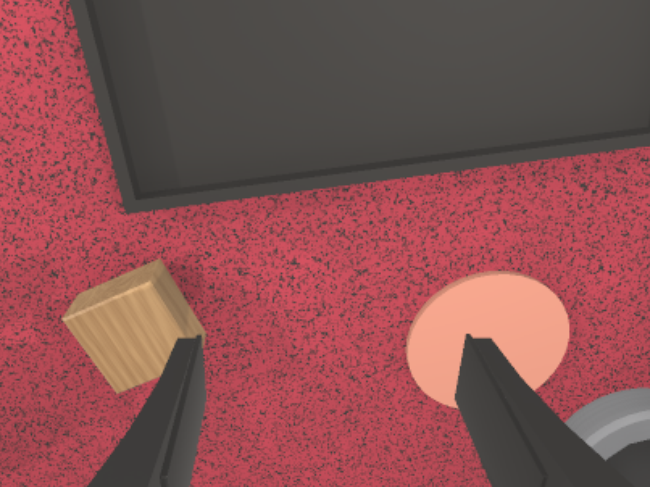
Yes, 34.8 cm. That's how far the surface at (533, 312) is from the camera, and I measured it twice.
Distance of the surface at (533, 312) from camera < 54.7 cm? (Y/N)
Y

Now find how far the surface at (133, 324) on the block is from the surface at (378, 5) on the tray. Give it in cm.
About 21.9 cm

